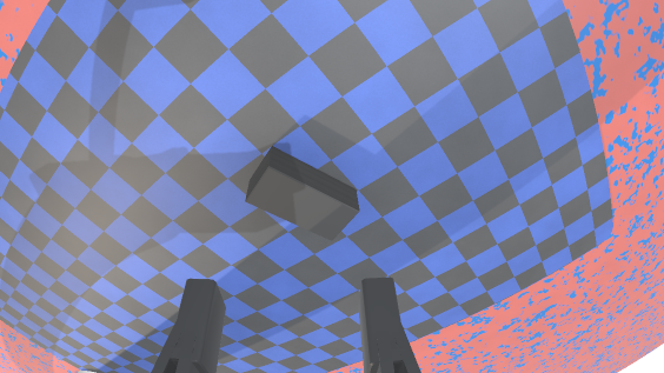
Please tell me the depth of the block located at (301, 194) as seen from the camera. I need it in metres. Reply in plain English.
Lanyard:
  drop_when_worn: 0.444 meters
Around 0.184 meters.

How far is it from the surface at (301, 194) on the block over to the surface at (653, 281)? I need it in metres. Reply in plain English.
0.443 meters

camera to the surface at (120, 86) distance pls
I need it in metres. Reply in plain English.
Close to 0.161 meters.

